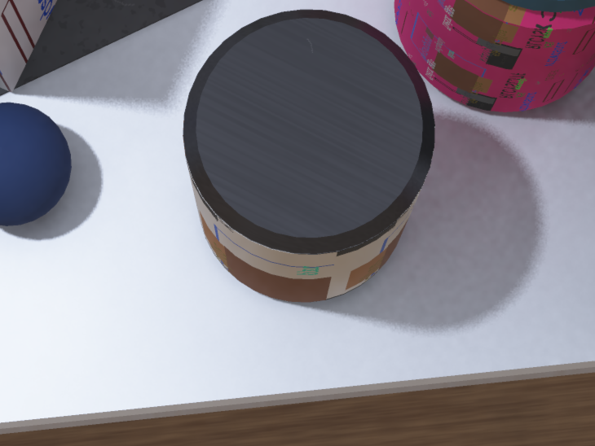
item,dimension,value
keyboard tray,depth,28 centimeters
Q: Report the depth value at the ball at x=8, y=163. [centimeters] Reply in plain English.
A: The distance from the camera to the ball at x=8, y=163 is 53.9 cm.
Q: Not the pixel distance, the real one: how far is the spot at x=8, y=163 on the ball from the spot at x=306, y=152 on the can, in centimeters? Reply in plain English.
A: The Euclidean distance from the spot at x=8, y=163 on the ball to the spot at x=306, y=152 on the can measures 11.9 cm.
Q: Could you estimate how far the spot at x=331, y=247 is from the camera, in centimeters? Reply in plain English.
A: The distance between the lens and the spot at x=331, y=247 is 47 cm.
